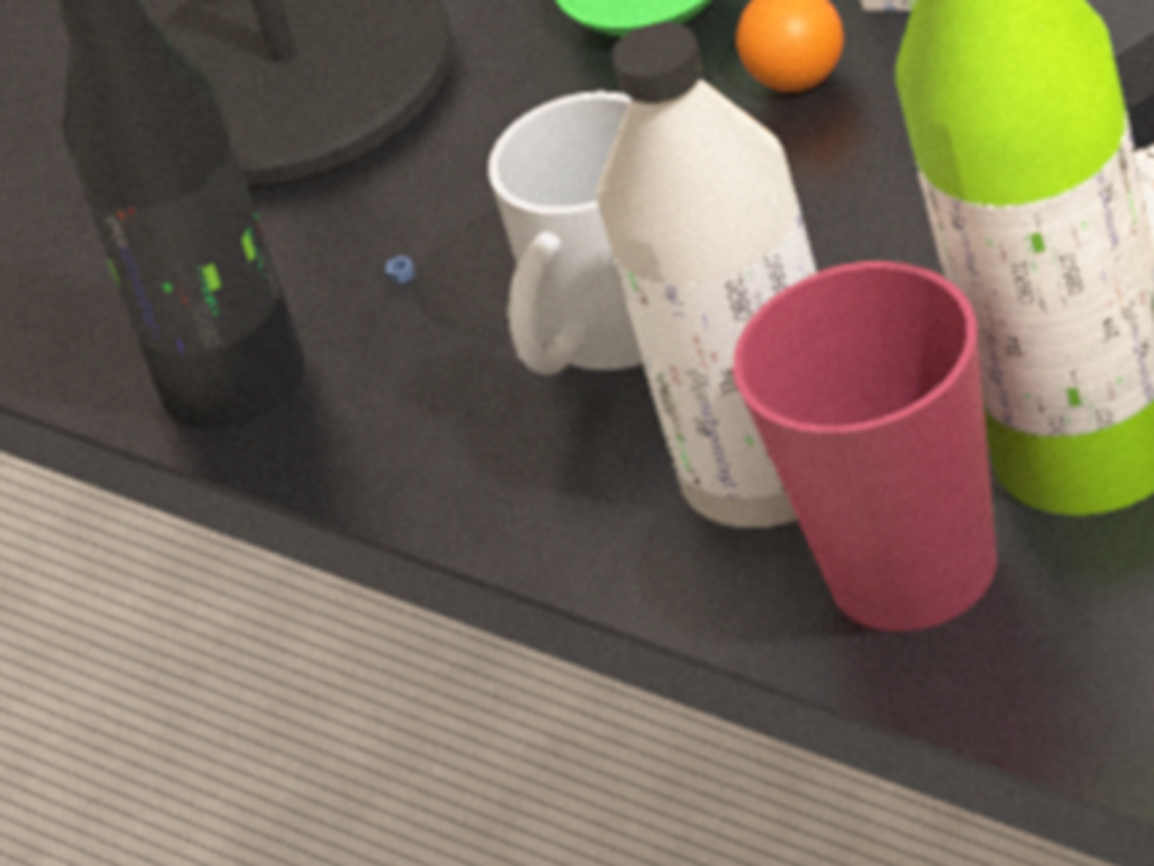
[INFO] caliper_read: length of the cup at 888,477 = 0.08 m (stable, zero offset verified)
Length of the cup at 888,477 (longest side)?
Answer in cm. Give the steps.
Real size ≈ 8.0 cm (given)
There's nothing to calculate: the length is 8.0 cm.
